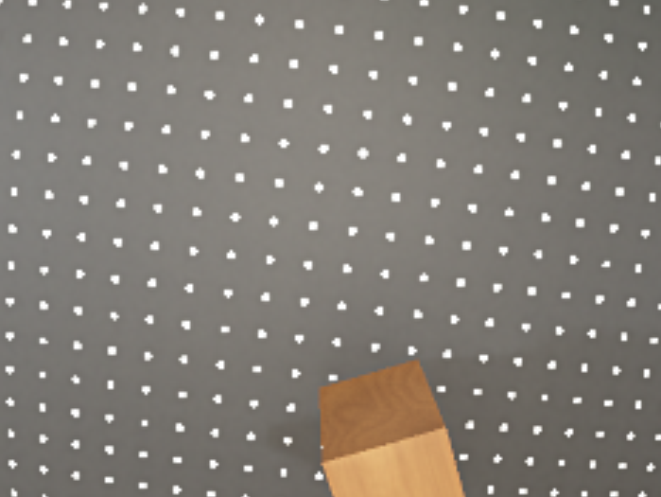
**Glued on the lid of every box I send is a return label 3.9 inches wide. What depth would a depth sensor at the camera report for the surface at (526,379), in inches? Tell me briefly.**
The z-distance from the camera to the surface at (526,379) is 7.6 inches.

